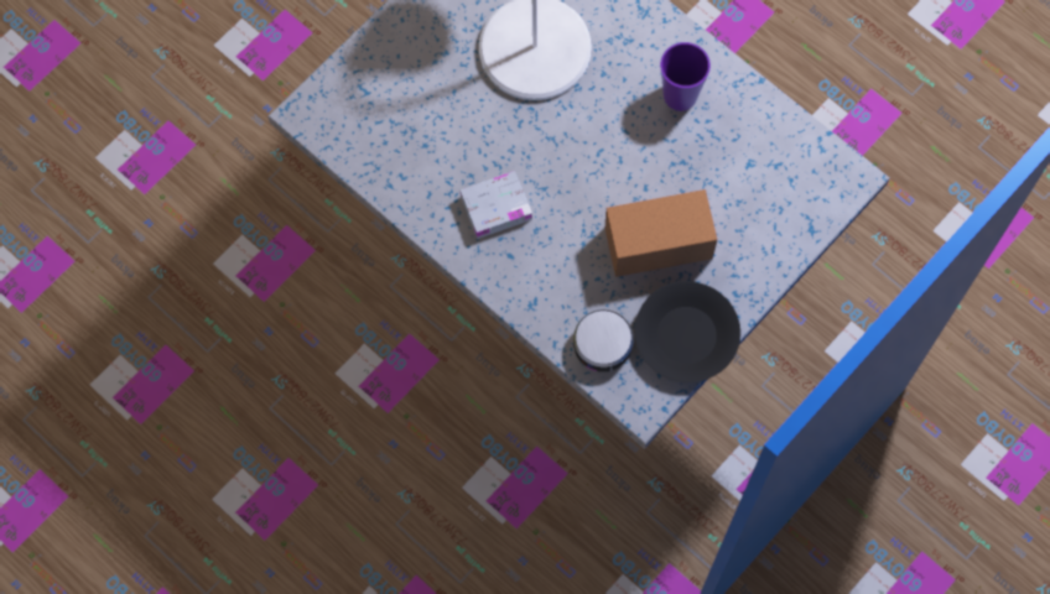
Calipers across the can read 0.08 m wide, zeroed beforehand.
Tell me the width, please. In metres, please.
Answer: 0.08 m
